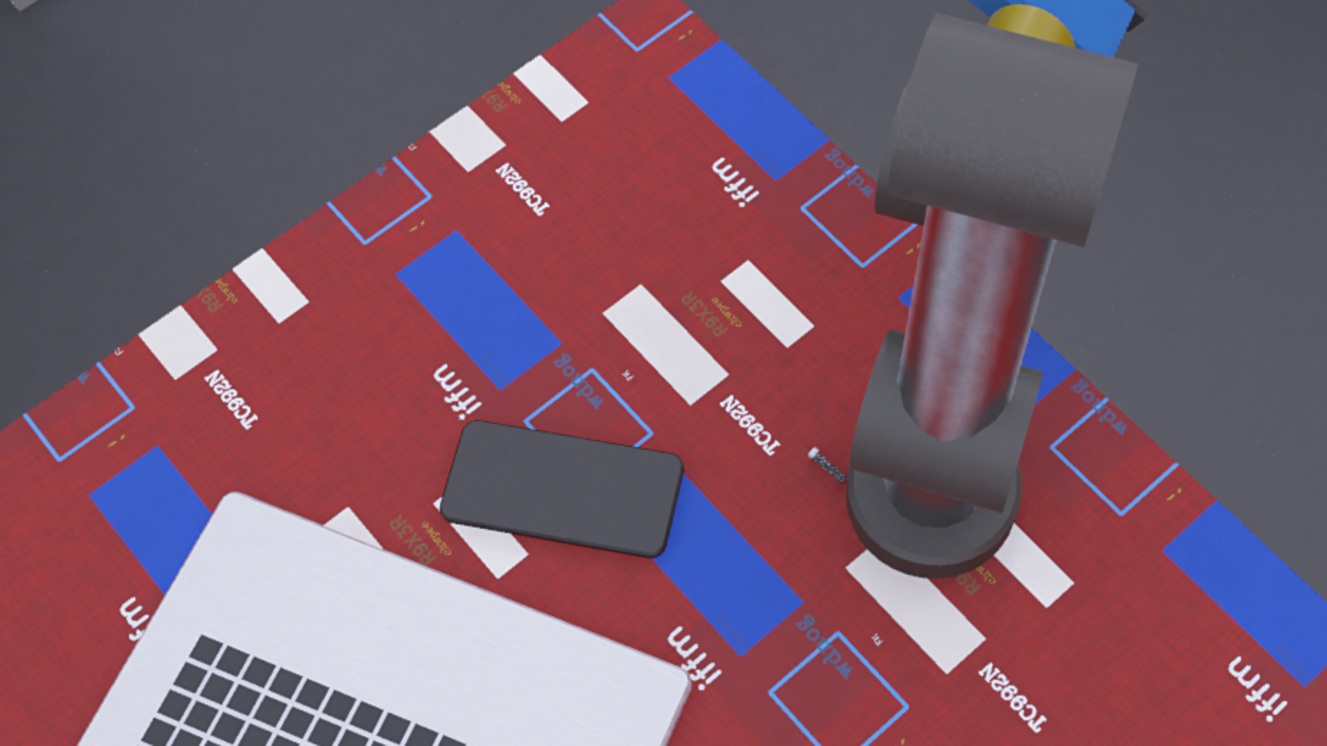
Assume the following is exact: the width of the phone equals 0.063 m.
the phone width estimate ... 0.063 m
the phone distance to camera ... 0.9 m
